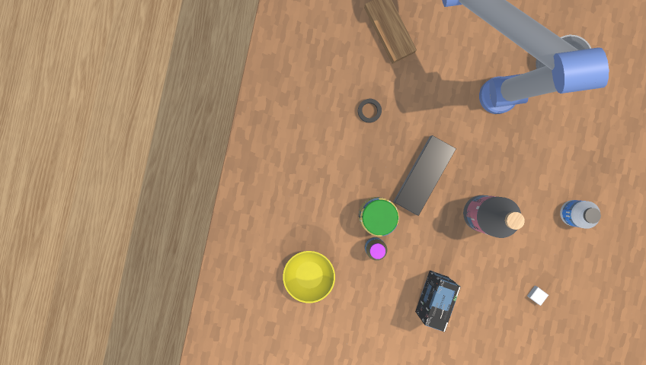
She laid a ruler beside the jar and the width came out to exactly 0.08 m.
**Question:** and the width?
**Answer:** 0.08 m.

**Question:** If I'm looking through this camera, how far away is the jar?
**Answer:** 1.62 m.

